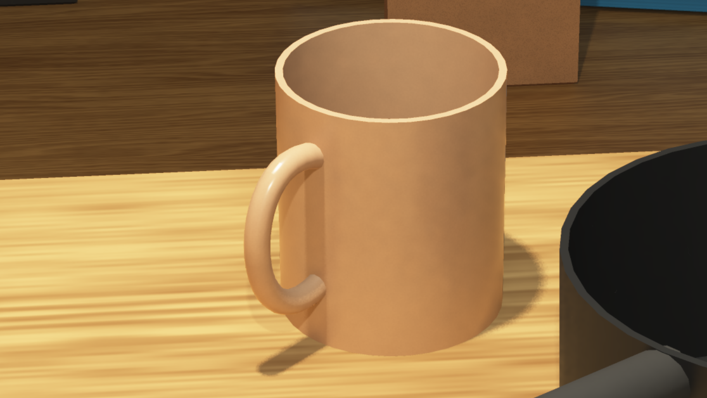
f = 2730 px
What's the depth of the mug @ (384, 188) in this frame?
101.8 centimeters
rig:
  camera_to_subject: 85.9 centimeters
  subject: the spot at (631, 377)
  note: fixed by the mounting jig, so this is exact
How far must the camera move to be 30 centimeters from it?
55.9 centimeters
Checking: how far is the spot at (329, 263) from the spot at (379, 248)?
2.3 centimeters
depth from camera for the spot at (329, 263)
104.2 centimeters
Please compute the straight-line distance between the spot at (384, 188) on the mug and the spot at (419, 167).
1.5 centimeters
